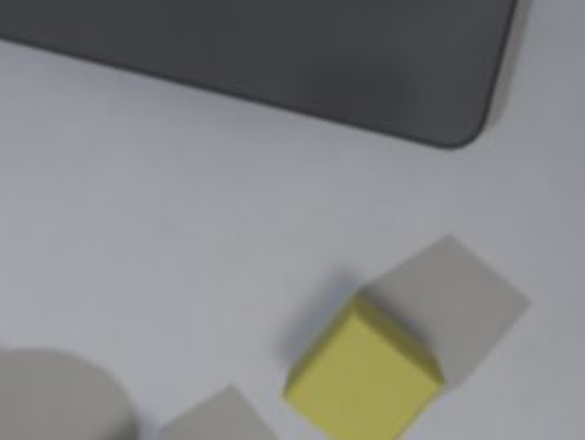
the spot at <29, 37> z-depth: 302 millimeters
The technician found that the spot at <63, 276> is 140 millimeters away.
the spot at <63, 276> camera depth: 140 millimeters
